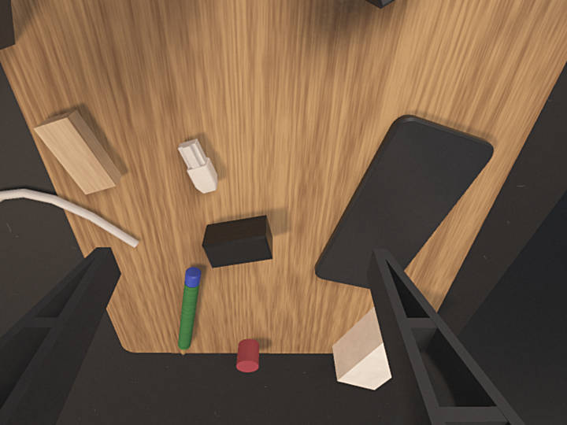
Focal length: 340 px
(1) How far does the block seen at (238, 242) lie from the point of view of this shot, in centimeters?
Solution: 23.7
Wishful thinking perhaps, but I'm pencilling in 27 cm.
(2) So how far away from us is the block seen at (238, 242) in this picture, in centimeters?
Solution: 23.7
